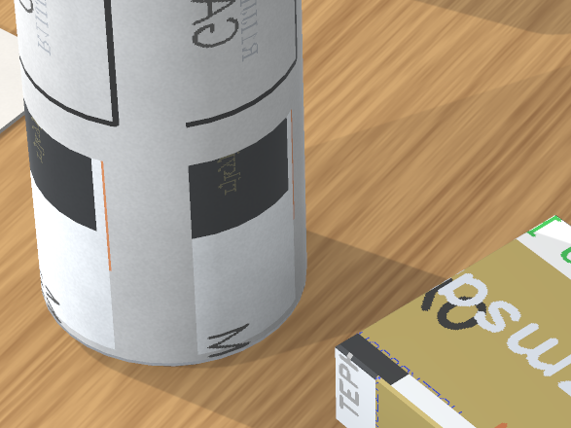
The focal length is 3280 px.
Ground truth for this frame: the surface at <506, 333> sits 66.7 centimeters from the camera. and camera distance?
66.7 centimeters

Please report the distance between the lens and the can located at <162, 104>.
Approx. 64.1 centimeters

